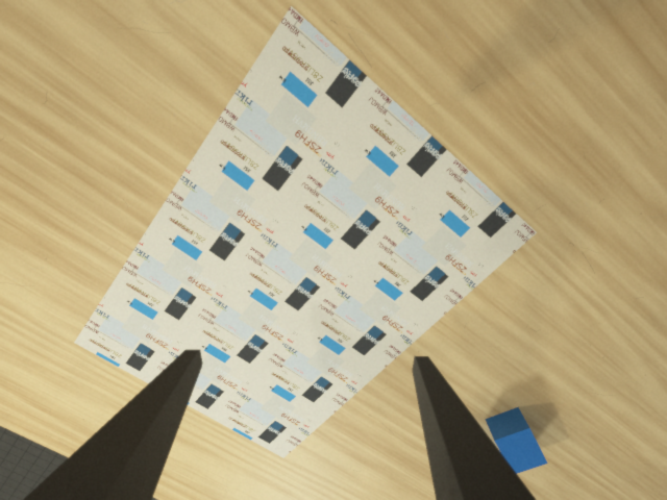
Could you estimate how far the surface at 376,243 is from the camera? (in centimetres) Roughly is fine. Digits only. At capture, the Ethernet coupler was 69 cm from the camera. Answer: 26
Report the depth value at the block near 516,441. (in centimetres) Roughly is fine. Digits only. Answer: 31
